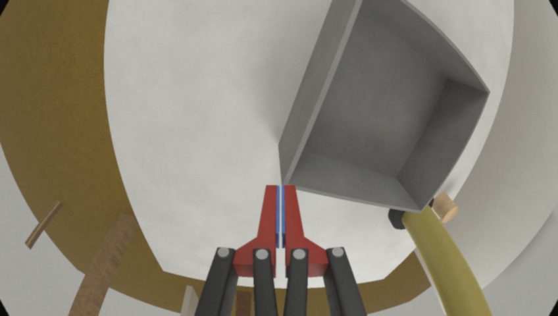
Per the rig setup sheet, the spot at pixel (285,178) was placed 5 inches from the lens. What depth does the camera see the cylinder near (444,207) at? Around 8.6 inches
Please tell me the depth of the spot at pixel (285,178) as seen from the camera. 5 inches
